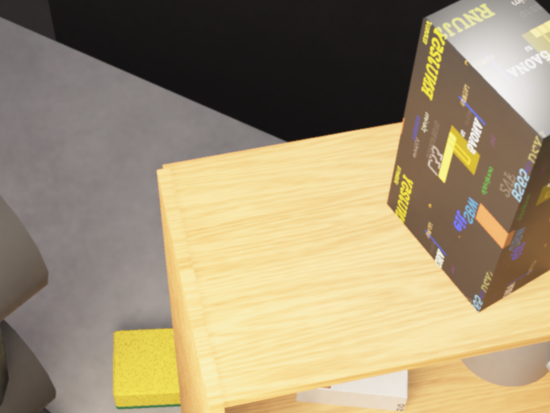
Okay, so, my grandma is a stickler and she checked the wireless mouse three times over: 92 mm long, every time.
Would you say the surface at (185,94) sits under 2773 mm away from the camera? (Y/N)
Y

